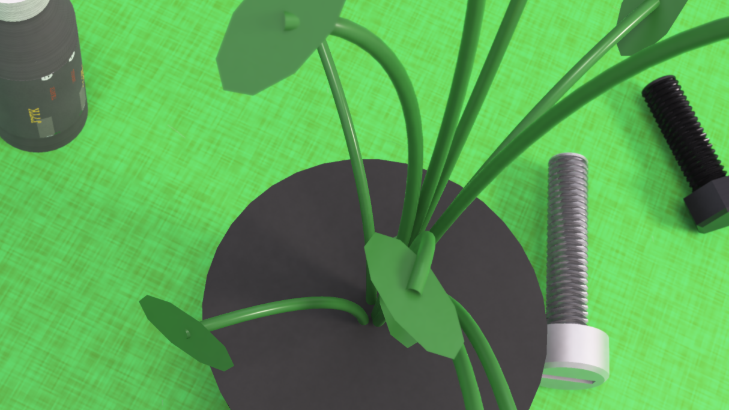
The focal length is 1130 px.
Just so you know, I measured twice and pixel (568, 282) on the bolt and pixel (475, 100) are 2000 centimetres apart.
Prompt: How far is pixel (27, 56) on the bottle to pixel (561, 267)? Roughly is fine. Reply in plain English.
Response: About 26 centimetres, straight-line.

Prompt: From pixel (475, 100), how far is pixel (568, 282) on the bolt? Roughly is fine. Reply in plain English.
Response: It looks closer to 24 centimetres, so I'd double-check that 2000 centimetres.

